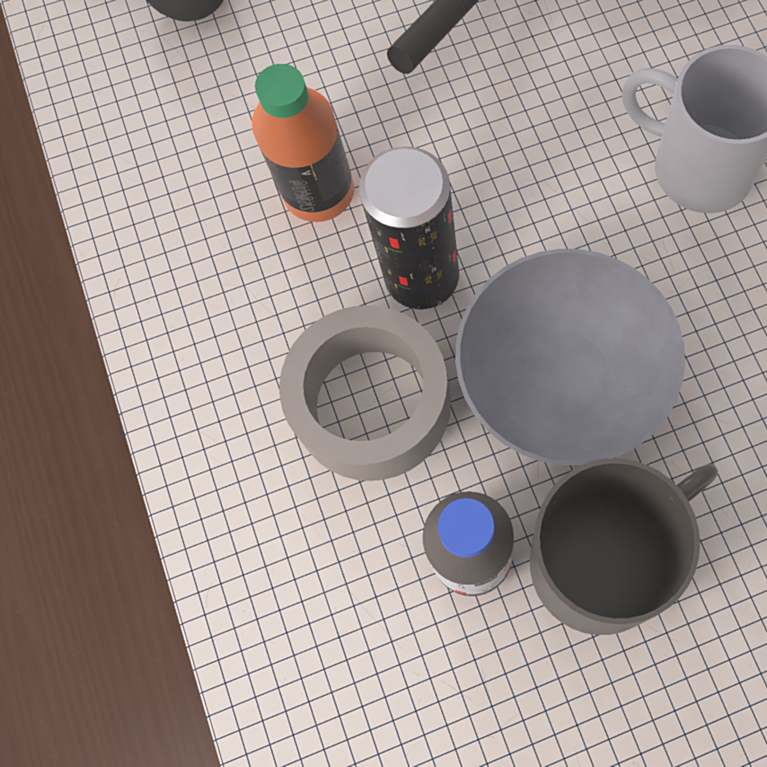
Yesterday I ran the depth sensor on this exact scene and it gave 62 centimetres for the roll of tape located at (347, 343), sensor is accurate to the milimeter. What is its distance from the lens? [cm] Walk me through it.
Distance from the camera = 62.0 cm (from the question)
There's nothing to calculate: the depth is 62.0 cm.
